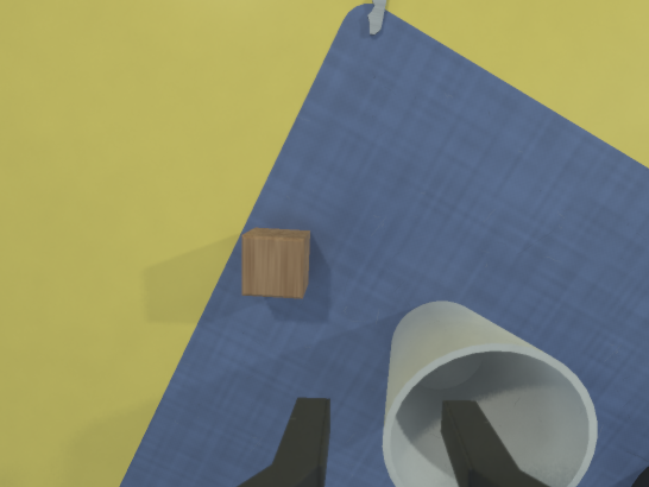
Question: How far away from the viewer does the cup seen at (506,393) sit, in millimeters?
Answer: approx. 196 mm

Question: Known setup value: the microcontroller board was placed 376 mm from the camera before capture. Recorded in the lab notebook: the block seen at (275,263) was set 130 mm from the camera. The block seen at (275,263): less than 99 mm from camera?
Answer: no

